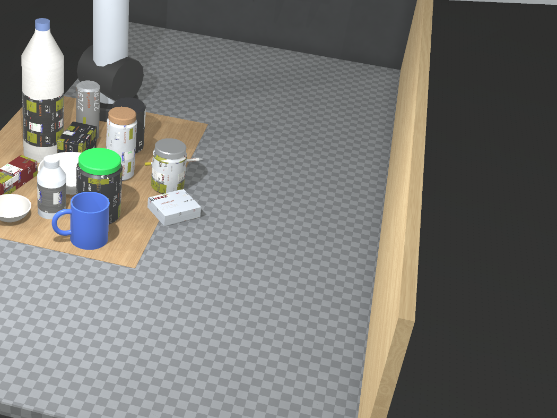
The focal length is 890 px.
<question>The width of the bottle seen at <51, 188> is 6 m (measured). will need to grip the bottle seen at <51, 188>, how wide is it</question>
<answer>Roughly 6 cm. The 6 m figure must have the wrong number or unit.</answer>
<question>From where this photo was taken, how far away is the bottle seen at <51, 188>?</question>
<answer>174 cm</answer>
